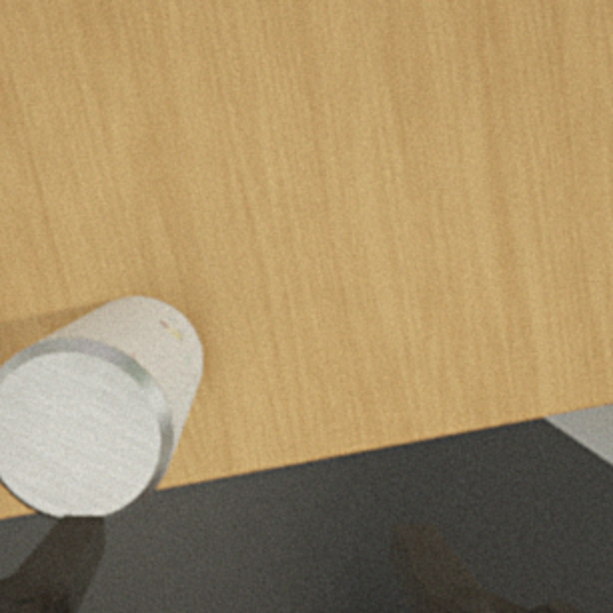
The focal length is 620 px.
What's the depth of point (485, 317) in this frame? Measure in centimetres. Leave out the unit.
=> 32.7
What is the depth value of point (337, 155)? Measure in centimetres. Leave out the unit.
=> 31
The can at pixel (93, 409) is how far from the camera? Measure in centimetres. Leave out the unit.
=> 19.4
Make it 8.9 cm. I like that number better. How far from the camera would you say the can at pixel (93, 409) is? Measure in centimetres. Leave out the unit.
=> 19.4
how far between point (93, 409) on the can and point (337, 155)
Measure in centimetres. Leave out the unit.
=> 17.8
